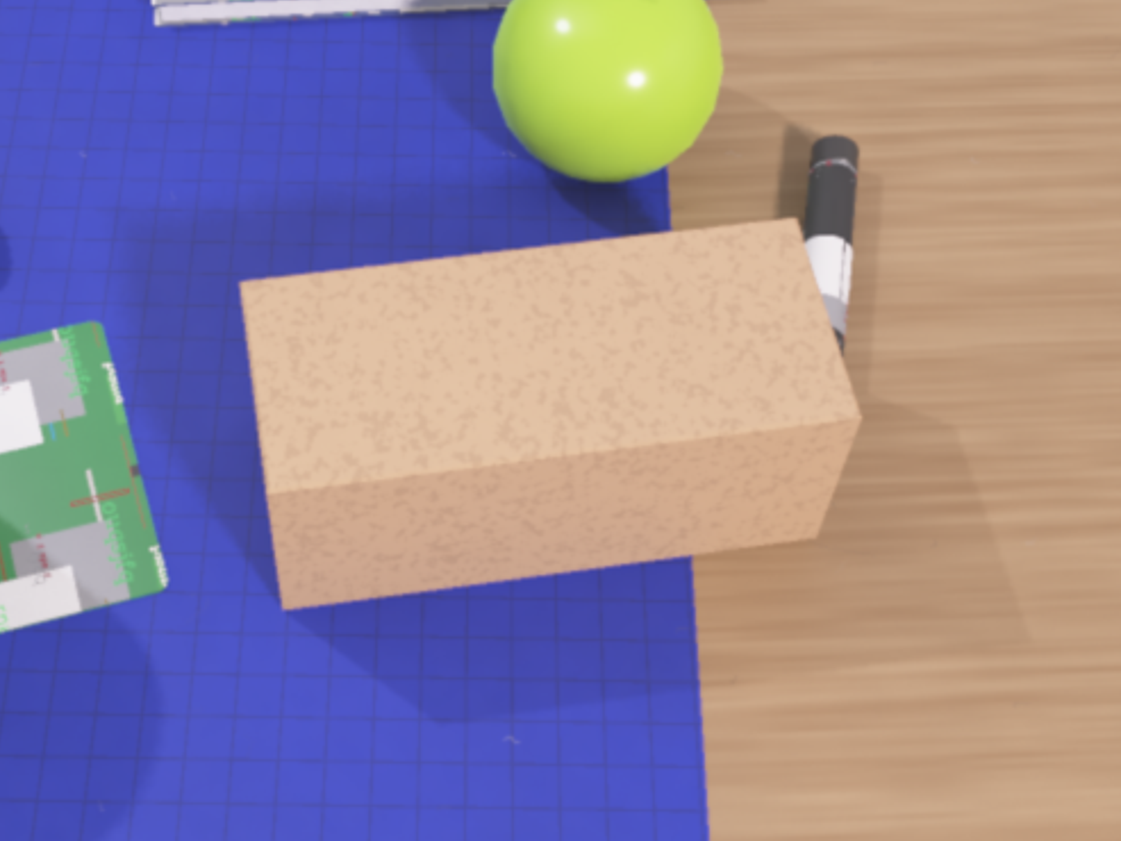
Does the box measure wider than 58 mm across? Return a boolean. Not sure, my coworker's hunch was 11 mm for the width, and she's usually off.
true
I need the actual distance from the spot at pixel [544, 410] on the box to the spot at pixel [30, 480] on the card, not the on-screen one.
That's roughly 141 mm.
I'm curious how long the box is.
About 135 mm, I think.
